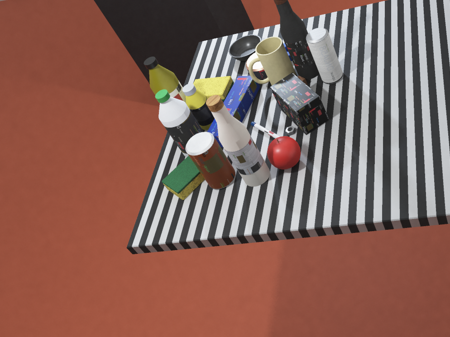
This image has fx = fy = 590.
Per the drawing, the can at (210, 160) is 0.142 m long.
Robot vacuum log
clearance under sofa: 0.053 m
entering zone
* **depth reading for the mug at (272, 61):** 1.499 m
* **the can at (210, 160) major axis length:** 0.142 m
